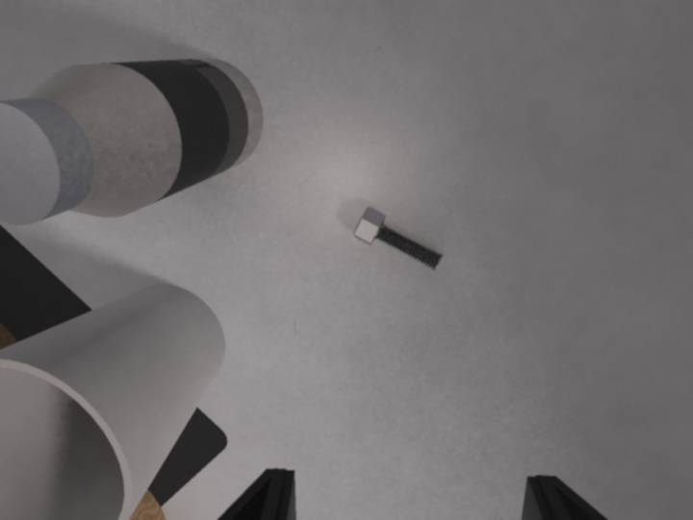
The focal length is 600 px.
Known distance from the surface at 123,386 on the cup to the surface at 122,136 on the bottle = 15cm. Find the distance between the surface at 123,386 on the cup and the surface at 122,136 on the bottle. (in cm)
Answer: 15cm
